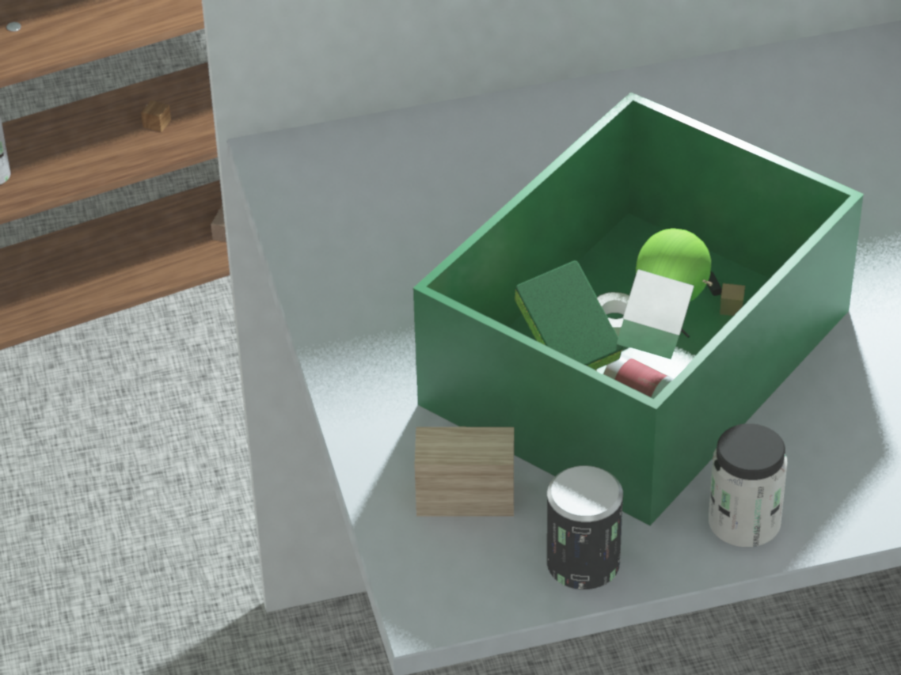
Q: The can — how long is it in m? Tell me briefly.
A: The longest visible dimension of the can is 0.13m.
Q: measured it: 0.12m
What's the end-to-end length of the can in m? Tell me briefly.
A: The longest visible dimension of the can is 0.12m.
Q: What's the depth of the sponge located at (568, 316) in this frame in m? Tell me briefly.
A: The camera depth at the sponge located at (568, 316) is 2.57m.
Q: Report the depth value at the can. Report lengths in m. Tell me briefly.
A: The can has a depth from the camera of 2.4m.
